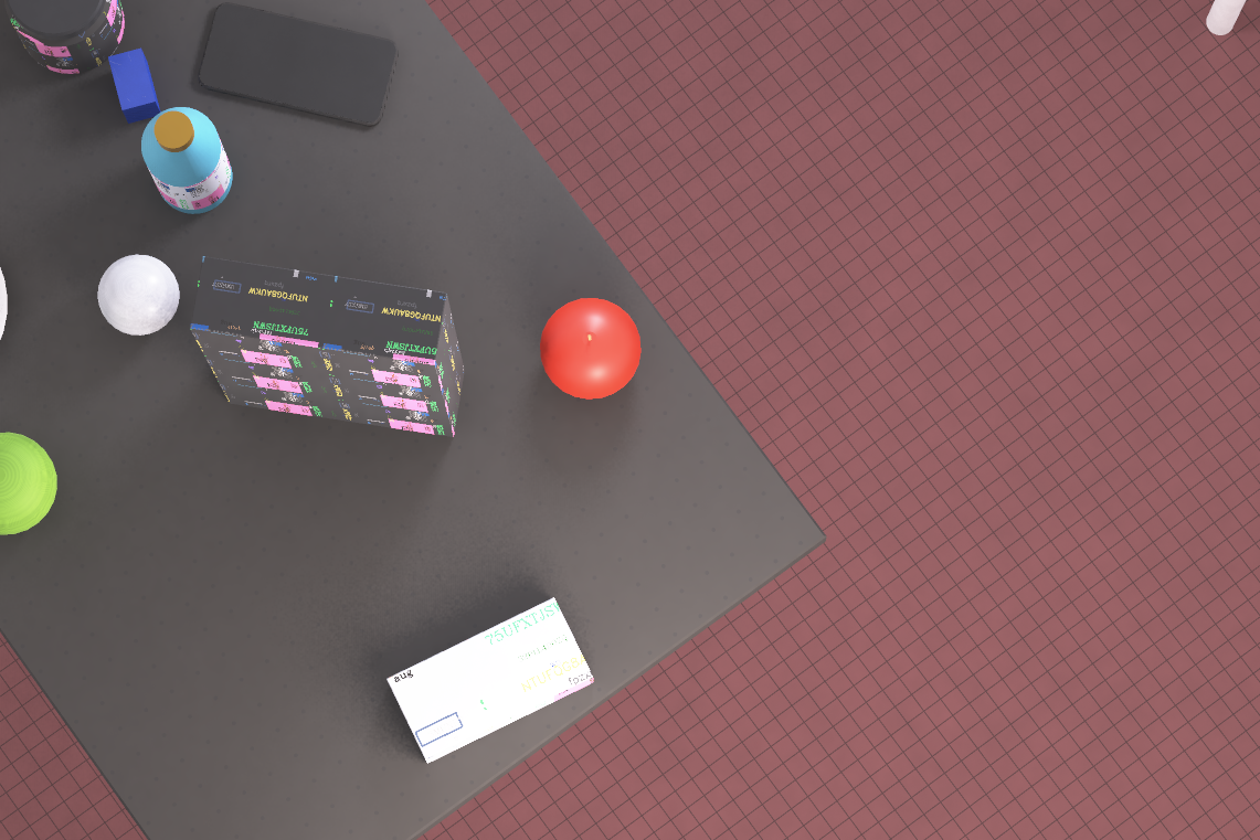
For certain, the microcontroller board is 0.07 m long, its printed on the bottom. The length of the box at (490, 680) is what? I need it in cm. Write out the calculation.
Depth ~ 331.4 cm
Opposite edges: (407, 720), (574, 639)
Apparent size = sqrt((574 - 407)**2 + (720 - 639)**2) = 186 px
Focal length ~ 4230 px
True size = depth * apparent size / focal length = 331.4 * 186 / 4230 = 14.6 cm
